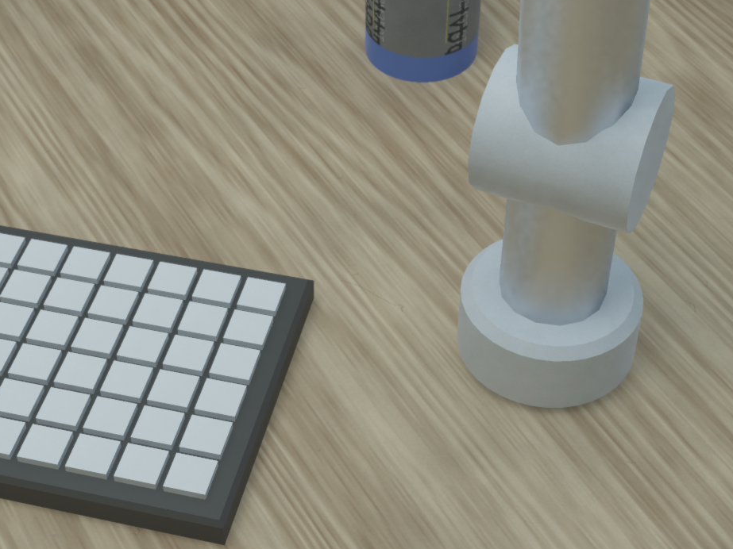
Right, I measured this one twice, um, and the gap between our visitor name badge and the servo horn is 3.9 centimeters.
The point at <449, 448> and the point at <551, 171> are 12.4 centimeters apart.
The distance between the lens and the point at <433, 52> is 77.9 centimeters.
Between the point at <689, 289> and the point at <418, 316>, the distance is 11.6 centimeters.
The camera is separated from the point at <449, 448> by 63.1 centimeters.
